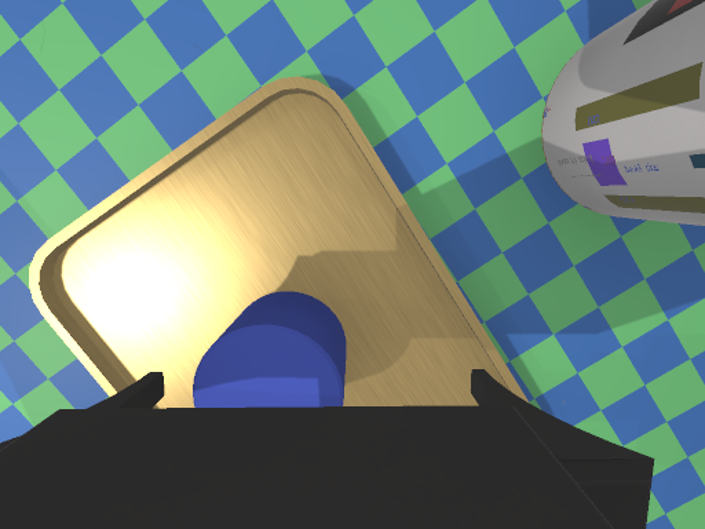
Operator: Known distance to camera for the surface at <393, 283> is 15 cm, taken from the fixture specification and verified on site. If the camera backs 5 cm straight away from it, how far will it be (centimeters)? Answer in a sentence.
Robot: That comes to 20 cm.
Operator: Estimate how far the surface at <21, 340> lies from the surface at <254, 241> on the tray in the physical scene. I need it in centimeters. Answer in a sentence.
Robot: Taking depth into account, the surface at <254, 241> on the tray and the surface at <21, 340> are 10.6 cm apart.
